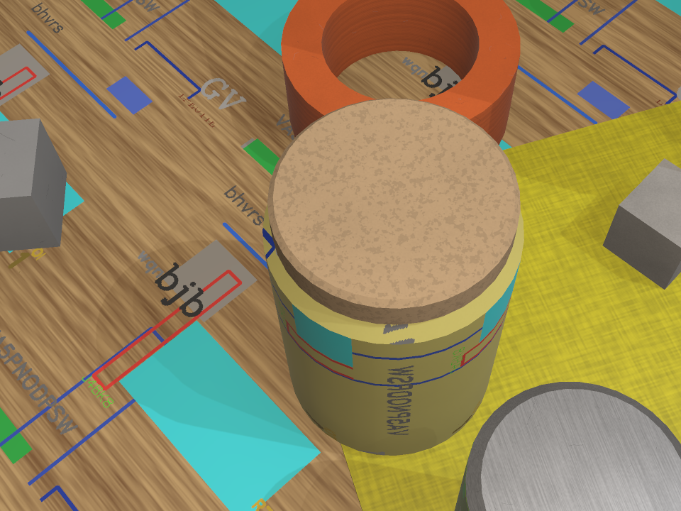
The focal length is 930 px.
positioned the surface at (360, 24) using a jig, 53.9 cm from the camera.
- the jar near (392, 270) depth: 31.6 cm
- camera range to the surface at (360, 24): 53.9 cm
